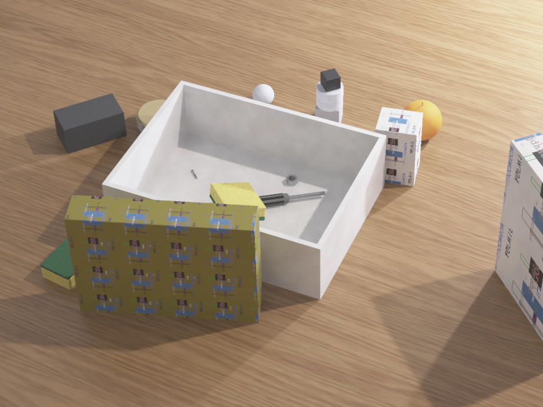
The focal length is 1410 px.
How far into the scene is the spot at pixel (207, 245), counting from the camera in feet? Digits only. 7.2
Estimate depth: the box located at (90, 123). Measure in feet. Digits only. 8.5
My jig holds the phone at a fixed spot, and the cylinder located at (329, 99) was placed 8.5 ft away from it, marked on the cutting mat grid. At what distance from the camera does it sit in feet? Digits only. 8.5
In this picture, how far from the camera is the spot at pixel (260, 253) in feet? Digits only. 7.4
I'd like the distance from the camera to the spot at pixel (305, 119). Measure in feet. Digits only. 8.2
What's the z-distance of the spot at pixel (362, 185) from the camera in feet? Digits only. 7.9
